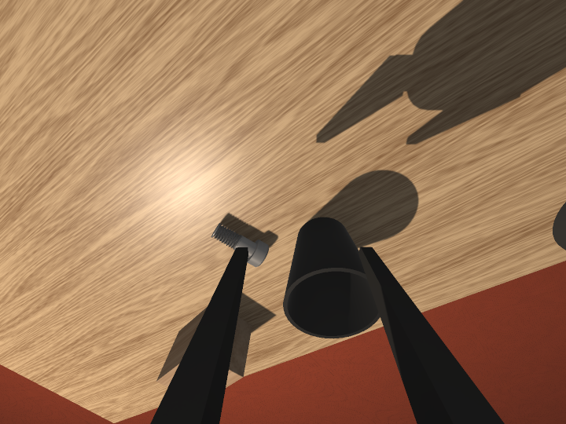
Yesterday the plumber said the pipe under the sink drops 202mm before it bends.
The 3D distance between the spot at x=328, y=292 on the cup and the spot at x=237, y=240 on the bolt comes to 96mm.
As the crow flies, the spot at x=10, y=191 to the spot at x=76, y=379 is 335mm.
